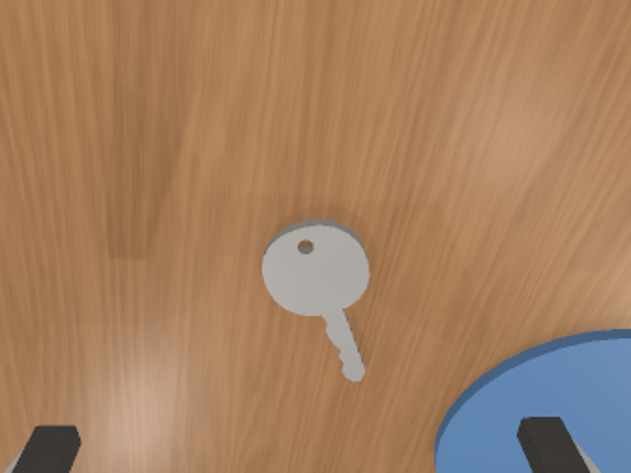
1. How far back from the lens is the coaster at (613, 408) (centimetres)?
I'd estimate 15.8 cm.
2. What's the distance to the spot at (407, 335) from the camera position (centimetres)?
Close to 14.9 cm.
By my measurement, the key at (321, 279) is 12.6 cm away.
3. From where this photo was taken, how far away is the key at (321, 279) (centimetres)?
The answer is 12.6 cm.
